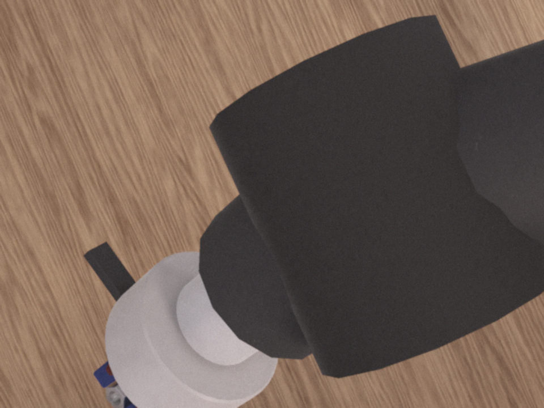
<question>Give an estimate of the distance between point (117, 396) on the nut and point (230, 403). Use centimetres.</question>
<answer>10.2</answer>
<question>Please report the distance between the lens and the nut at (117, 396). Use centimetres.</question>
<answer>44.9</answer>
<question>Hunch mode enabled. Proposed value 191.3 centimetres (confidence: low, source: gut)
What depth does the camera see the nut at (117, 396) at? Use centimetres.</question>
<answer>44.9</answer>
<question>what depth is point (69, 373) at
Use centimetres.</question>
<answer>78.4</answer>
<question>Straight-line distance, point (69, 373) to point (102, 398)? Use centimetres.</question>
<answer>3.8</answer>
